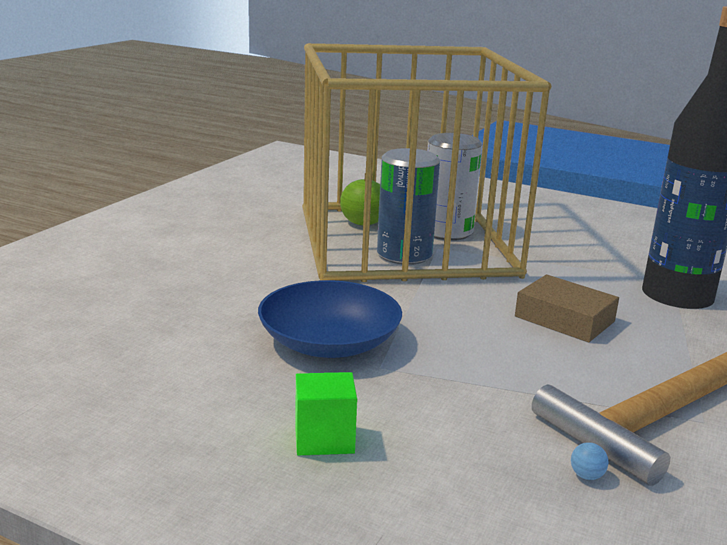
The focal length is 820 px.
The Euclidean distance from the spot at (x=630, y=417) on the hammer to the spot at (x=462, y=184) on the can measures 428 millimetres.
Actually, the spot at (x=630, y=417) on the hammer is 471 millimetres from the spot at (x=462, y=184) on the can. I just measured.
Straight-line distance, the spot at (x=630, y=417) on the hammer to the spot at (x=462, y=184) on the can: 471 millimetres.
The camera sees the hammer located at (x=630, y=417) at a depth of 694 millimetres.
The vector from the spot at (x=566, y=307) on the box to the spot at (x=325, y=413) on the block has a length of 338 millimetres.
